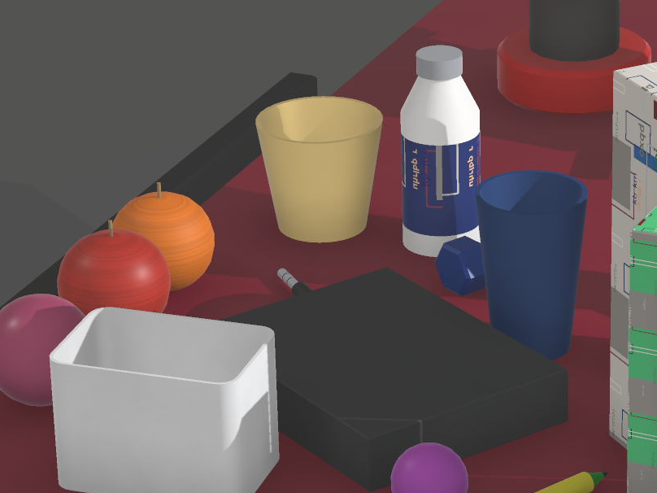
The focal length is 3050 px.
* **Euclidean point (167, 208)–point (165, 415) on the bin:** 0.28 meters.
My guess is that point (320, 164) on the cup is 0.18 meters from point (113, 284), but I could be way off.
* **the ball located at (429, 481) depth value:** 1.66 meters.
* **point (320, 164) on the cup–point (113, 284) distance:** 0.2 meters.
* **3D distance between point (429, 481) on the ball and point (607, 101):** 0.62 meters.
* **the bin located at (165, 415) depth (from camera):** 1.68 meters.
